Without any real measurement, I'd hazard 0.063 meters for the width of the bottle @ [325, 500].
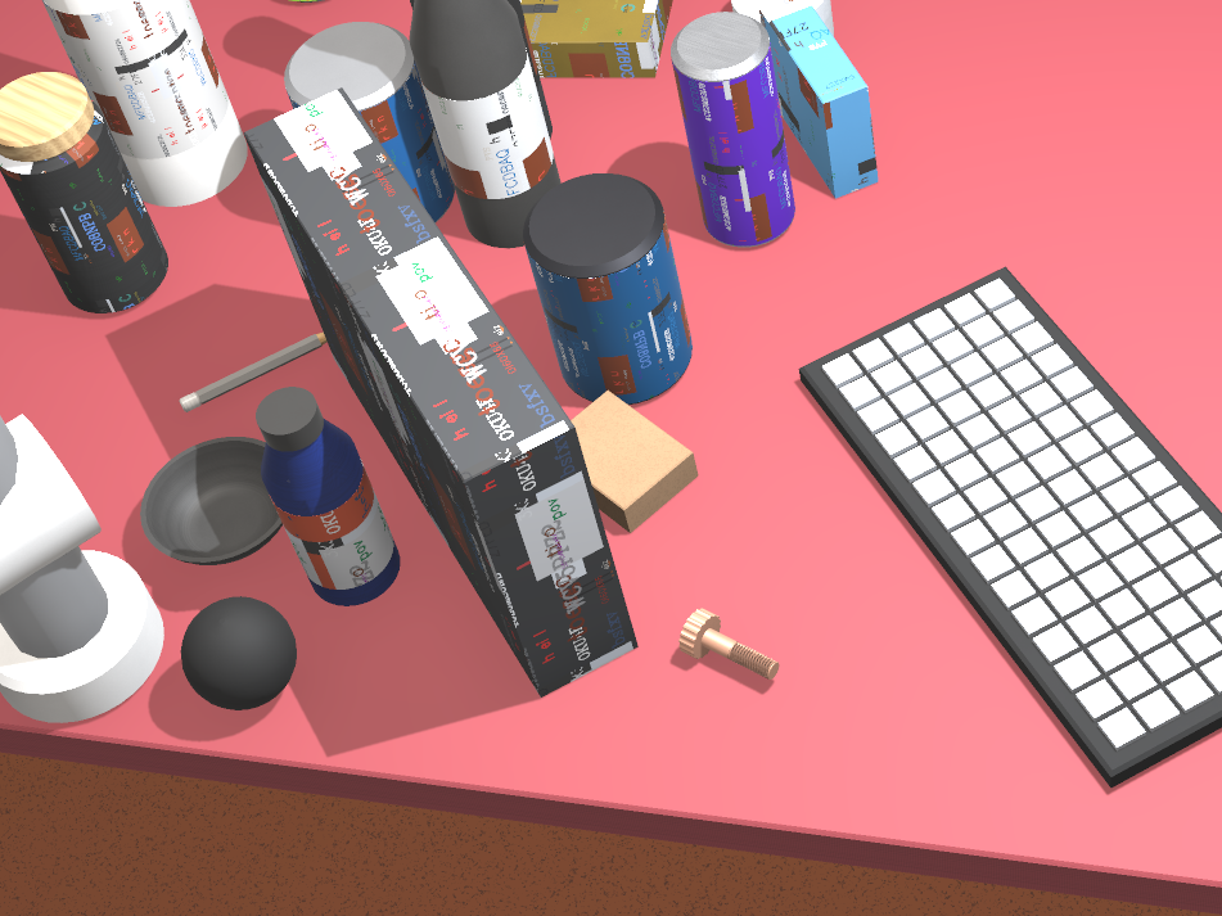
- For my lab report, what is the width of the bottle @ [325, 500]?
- The bottle @ [325, 500]: about 0.047 meters.
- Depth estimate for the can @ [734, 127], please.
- Roughly 1.265 meters from the viewpoint.
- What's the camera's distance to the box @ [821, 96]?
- 1.301 meters.
